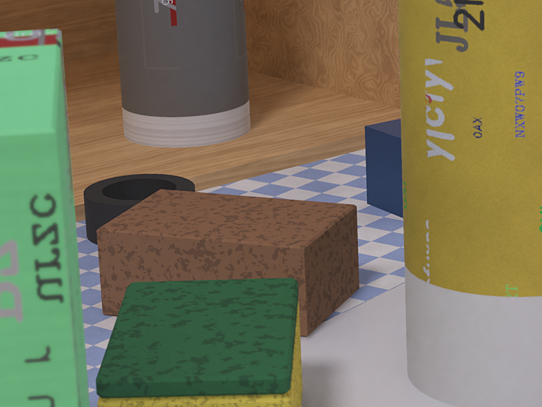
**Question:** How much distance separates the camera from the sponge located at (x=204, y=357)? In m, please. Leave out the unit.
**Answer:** 0.569

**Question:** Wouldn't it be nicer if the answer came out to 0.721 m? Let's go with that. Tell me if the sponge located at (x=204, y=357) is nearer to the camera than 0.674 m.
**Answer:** Yes

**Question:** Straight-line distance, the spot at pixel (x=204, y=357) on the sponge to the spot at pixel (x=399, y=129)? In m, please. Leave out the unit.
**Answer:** 0.283

